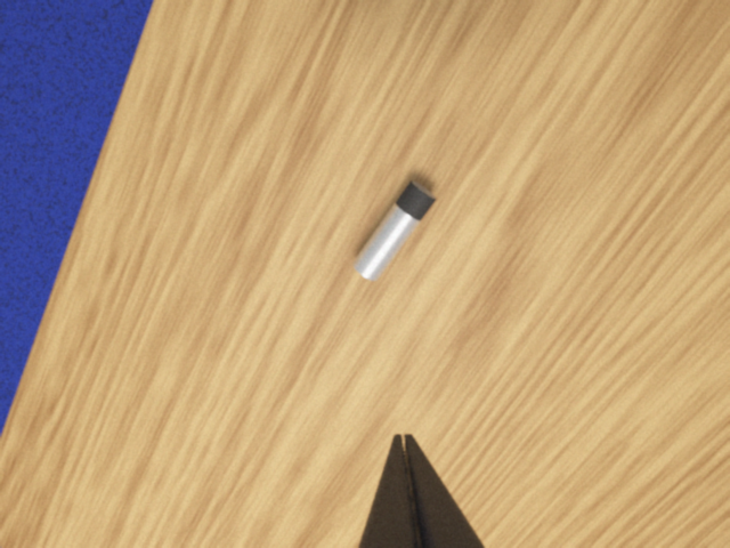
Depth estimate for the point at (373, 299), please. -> Approx. 393 mm
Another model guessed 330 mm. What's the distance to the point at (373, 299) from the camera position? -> Approx. 393 mm
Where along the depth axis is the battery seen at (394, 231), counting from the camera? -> Approx. 351 mm
